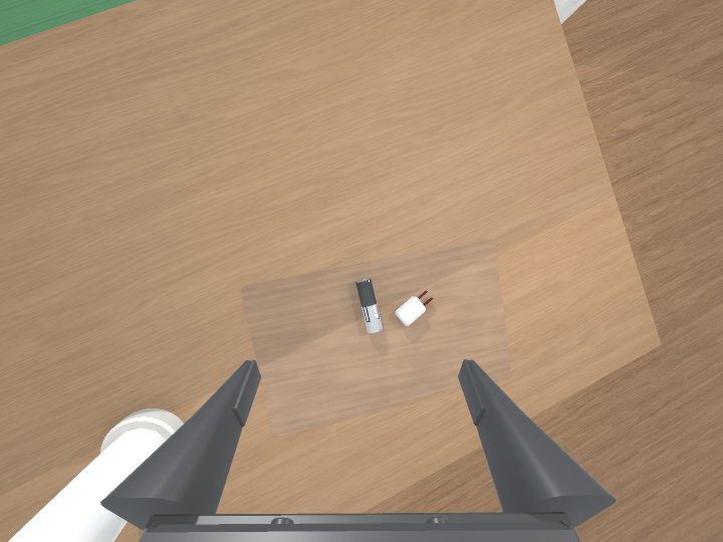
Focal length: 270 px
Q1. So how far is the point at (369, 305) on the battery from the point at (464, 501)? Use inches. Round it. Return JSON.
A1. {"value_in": 62}

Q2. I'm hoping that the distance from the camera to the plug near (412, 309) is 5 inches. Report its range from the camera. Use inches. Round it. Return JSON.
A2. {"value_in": 14}

